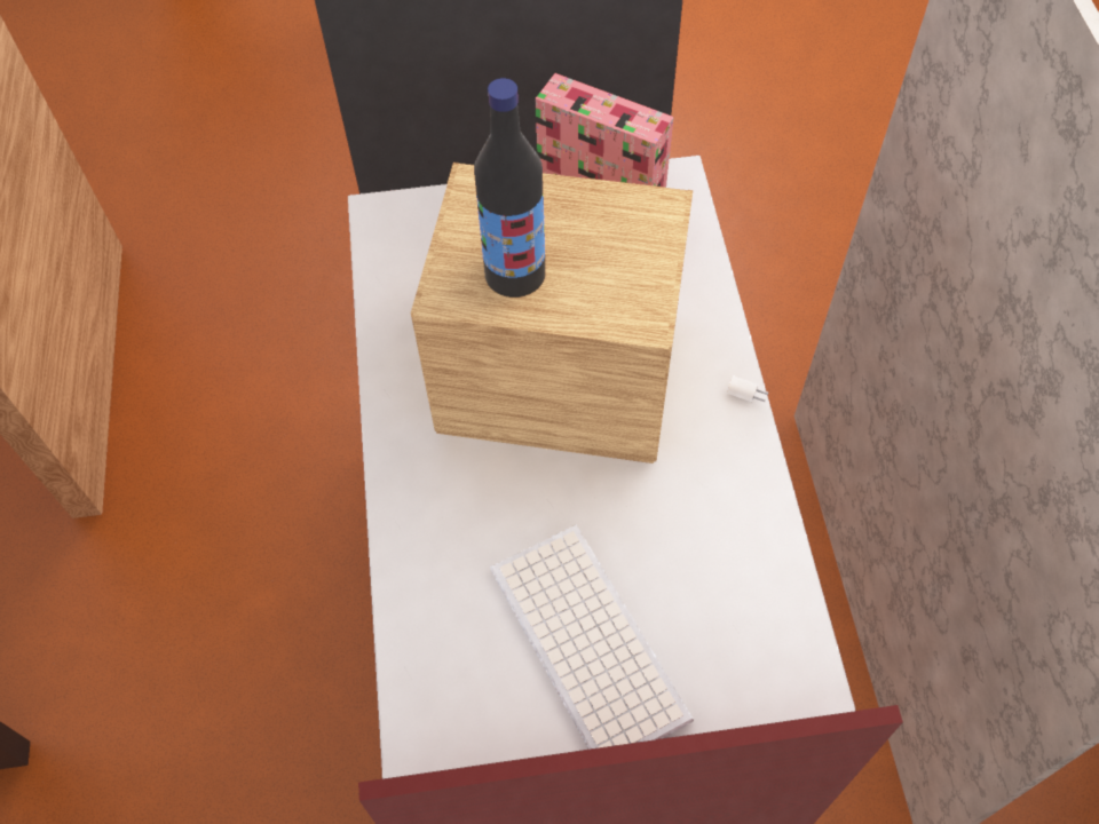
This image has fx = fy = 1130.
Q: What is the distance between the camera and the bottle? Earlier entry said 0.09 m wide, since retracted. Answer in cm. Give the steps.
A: Actual size ≈ 7.2 cm
Edge pixels: (477, 189), (542, 186)
Size in pixels = √((542 - 477)² + (189 - 186)²) = 65 px
Distance from the camera = focal length × actual size / size in pixels = 1130 × 7.2 / 65 = 125.2 cm
